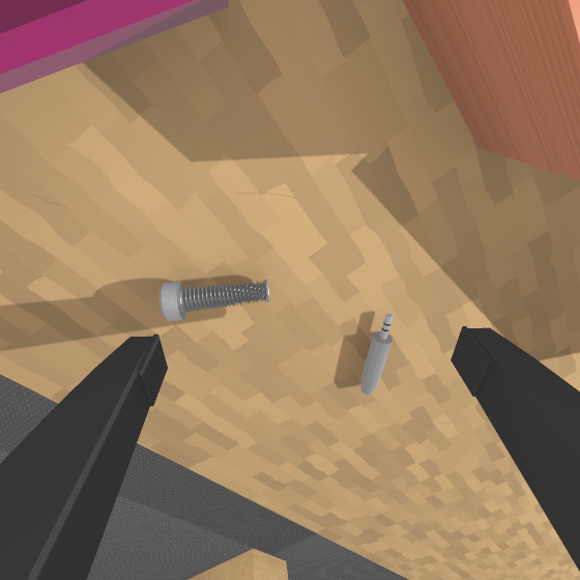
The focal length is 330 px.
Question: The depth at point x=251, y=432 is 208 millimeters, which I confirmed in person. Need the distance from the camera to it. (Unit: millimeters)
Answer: 208

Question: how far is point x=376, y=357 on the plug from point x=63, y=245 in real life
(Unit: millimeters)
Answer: 149

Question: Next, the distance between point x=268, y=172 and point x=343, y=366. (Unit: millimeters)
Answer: 114

